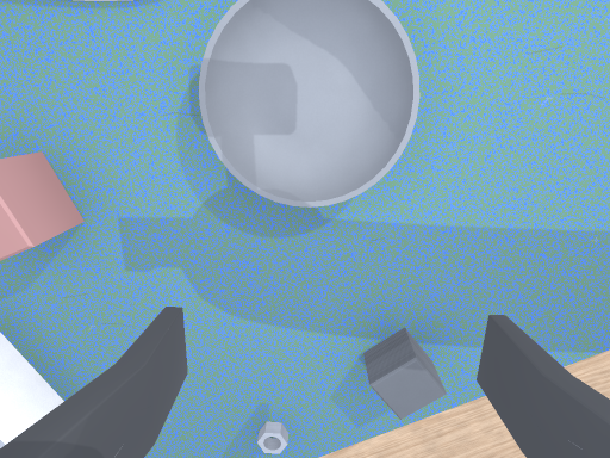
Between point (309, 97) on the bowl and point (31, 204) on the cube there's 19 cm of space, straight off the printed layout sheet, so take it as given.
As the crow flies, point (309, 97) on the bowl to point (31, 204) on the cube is 19 cm.
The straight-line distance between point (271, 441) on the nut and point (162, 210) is 23 cm.
